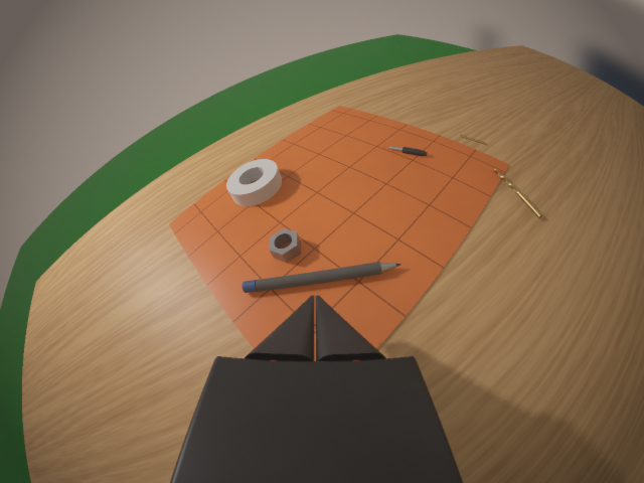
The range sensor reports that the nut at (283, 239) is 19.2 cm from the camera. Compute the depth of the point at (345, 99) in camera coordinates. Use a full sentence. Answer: Measured from the camera, the point at (345, 99) is 33.8 cm away.
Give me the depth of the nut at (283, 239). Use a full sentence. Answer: The nut at (283, 239) is at a depth of 19.2 cm.
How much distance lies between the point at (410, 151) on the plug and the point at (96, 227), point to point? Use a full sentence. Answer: In the real scene, the point at (410, 151) on the plug and the point at (96, 227) are separated by 42 cm, point to point.
